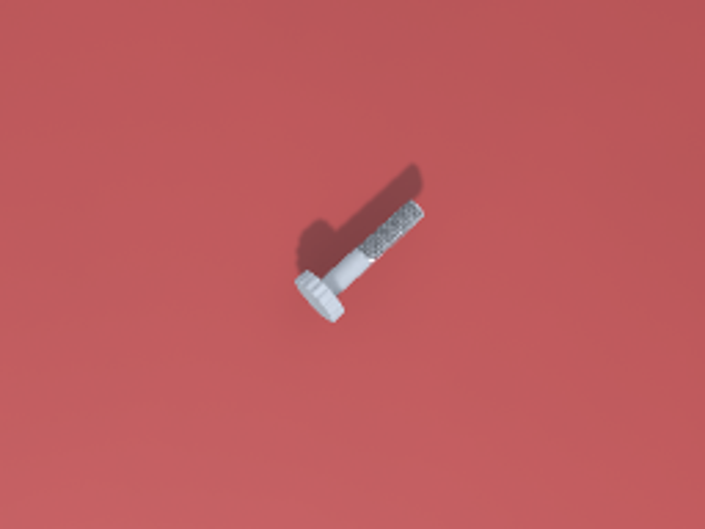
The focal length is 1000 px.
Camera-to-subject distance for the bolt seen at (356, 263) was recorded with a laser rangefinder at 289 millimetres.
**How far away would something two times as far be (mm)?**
578 millimetres

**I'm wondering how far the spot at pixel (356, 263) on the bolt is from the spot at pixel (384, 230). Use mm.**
roughly 13 millimetres

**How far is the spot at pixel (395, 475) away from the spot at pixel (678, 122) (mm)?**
roughly 145 millimetres

